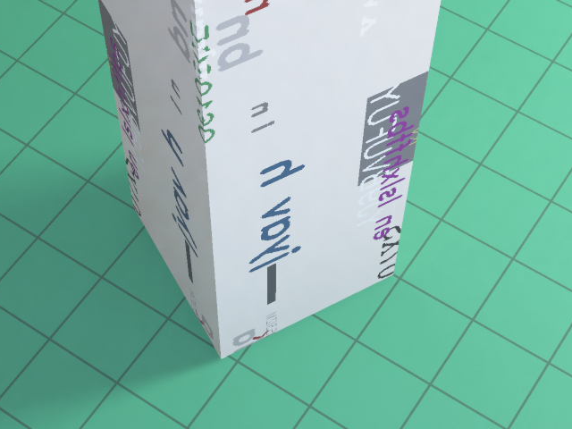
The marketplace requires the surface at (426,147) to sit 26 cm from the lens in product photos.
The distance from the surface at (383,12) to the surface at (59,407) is 18 cm.
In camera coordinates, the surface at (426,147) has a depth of 47 cm.
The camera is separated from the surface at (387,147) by 37 cm.
